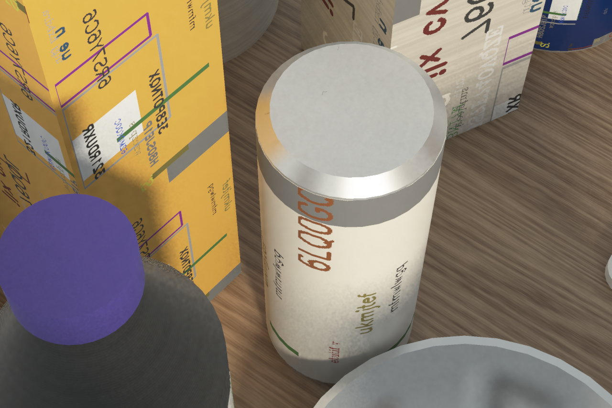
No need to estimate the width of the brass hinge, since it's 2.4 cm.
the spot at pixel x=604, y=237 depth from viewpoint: 47 cm
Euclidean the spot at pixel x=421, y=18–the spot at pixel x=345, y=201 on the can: 11 cm
